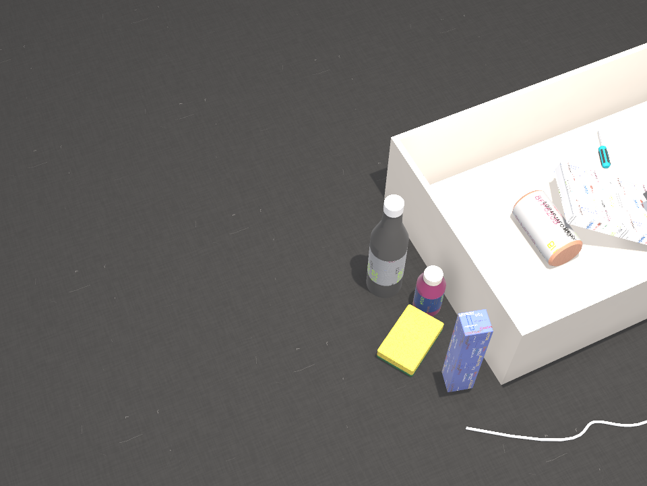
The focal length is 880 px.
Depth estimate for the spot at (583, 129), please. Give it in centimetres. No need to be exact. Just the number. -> 167
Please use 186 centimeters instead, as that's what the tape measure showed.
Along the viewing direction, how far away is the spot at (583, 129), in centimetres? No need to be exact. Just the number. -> 186
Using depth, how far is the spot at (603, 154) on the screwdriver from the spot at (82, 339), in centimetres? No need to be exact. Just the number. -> 109
